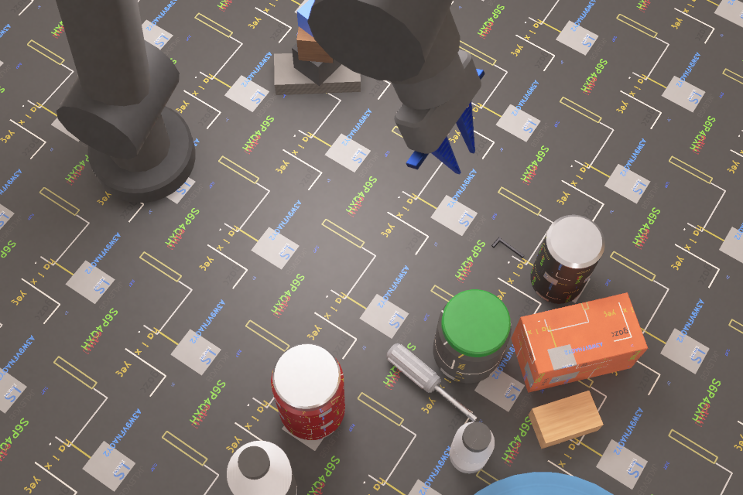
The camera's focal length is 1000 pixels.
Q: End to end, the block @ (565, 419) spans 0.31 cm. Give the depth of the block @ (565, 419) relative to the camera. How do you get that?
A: 0.31 cm can't be right, so I'll go by the picture.
True span ≈ 7.5 cm
Endpoints: (534, 429), (596, 409)
Apparent span = √((596 − 534)² + (429 − 409)²) = 65 px
Depth = focal length × true span / apparent span = 1000 × 7.5 / 65 = 115.4 cm
